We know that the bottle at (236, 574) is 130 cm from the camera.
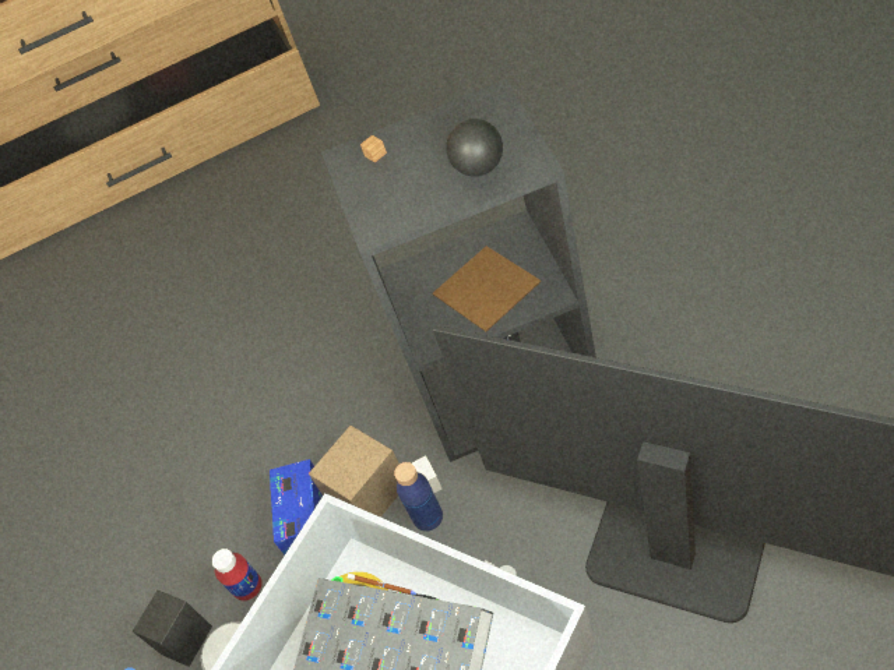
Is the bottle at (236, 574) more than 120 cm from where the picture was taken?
yes
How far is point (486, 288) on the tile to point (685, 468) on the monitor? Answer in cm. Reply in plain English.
I get 36.6 cm.
